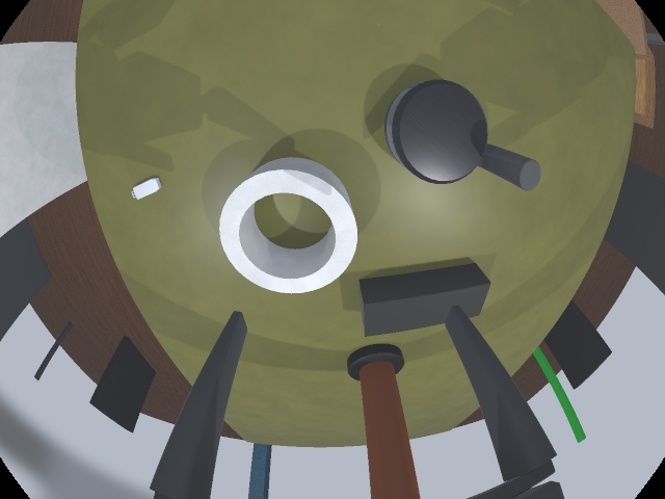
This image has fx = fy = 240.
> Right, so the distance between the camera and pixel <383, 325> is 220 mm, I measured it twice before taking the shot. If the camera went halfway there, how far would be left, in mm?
Going by the figure you gave, it's 110 mm.
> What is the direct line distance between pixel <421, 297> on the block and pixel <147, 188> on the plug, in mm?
The Euclidean distance from pixel <421, 297> on the block to pixel <147, 188> on the plug measures 264 mm.
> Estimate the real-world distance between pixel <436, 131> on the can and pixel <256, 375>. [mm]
The segment joining pixel <436, 131> on the can and pixel <256, 375> has a length of 384 mm.
